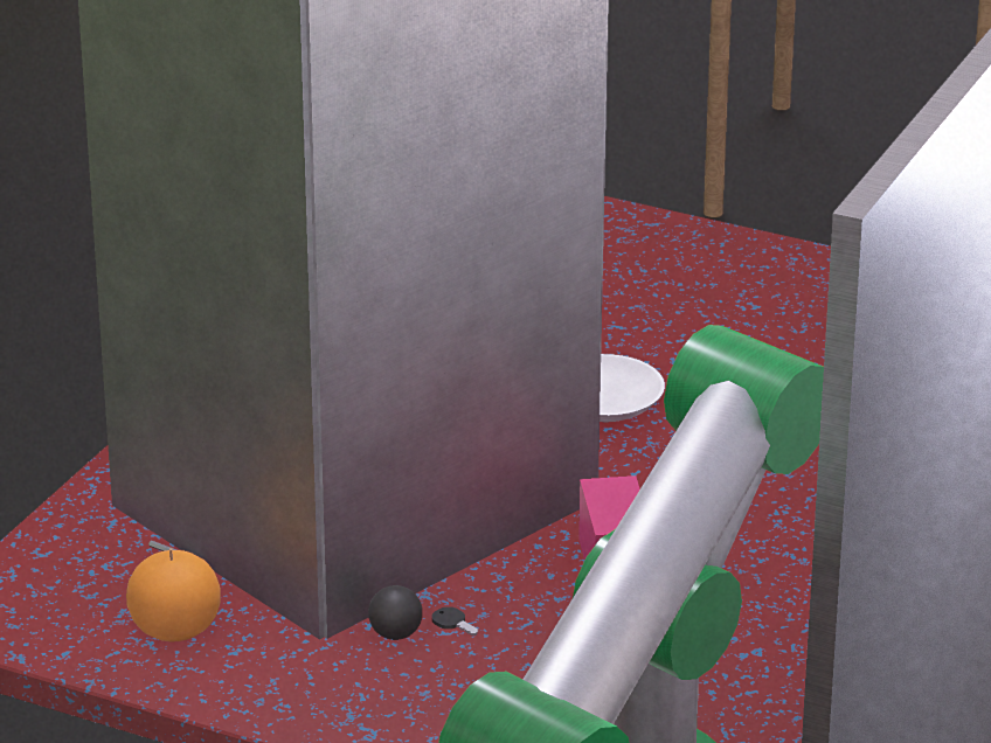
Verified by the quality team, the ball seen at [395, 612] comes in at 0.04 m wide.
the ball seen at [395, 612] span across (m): 0.04
